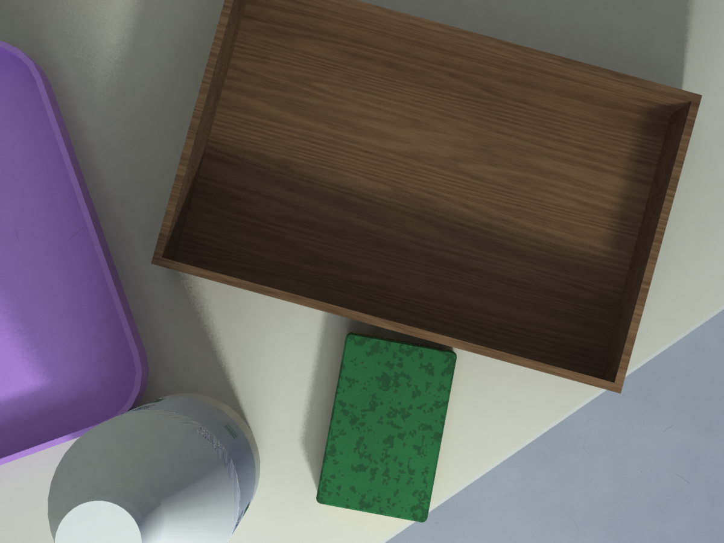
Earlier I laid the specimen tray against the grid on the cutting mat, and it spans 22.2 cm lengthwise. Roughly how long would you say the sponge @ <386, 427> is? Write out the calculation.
Distance from the camera ≈ 88.2 cm
Edge pixels: (370, 512), (402, 341)
Size in pixels = sqrt((402 - 370)^2 + (512 - 341)^2) = 174 px
Focal length ≈ 1780 px
Actual size = distance from the camera * size in pixels / focal length = 88.2 * 174 / 1780 = 8.6 cm
